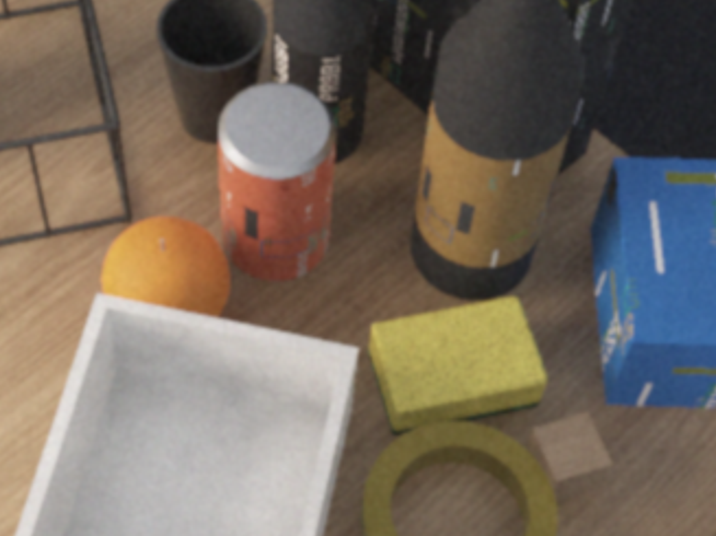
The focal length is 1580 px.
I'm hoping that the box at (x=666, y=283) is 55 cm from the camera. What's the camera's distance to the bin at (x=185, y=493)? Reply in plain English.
Roughly 89.2 cm.

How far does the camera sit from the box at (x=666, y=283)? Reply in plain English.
The box at (x=666, y=283) sits about 89 cm away.

